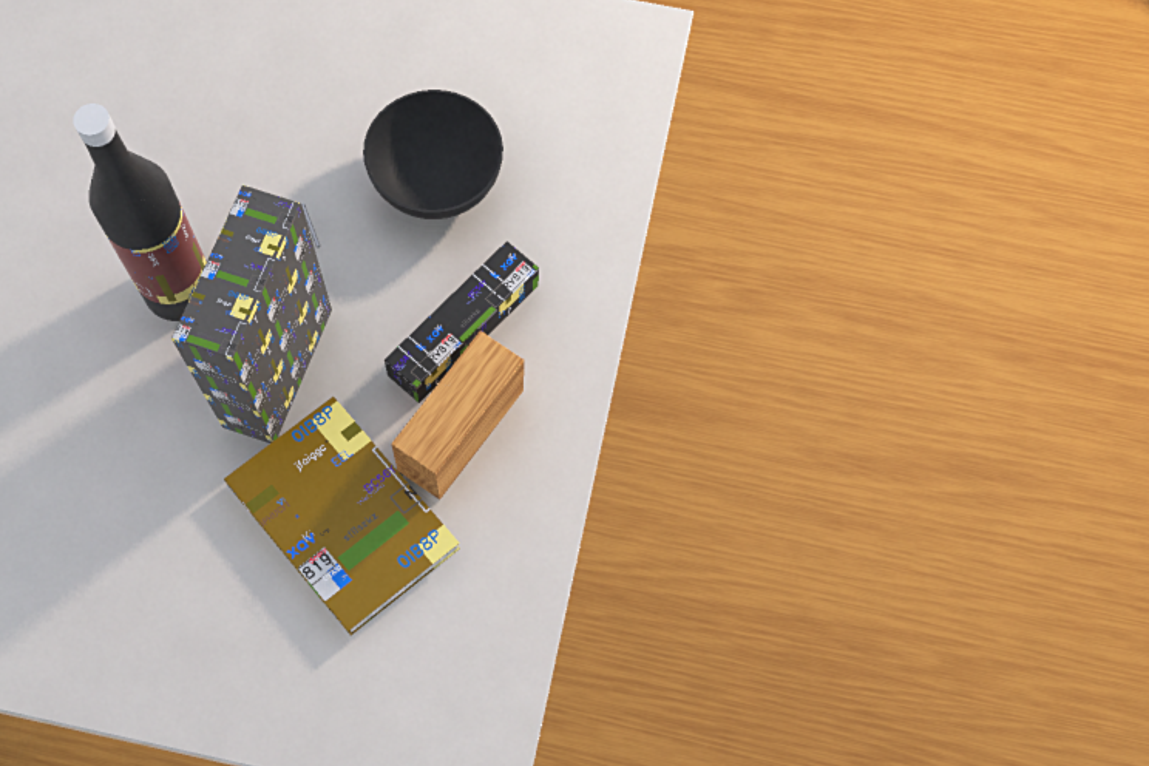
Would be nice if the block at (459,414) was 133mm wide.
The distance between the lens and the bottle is 1177mm.
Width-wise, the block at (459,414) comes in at 71mm.
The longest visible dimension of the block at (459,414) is 158mm.
